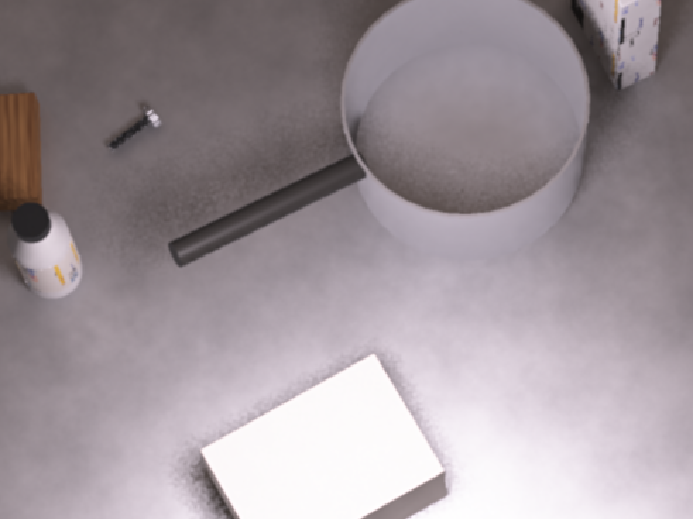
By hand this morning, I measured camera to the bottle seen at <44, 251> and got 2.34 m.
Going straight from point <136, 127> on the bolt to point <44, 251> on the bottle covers 0.15 m.
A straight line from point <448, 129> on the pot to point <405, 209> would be 0.13 m long.
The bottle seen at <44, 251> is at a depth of 2.34 m.
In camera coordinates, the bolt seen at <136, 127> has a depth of 2.45 m.
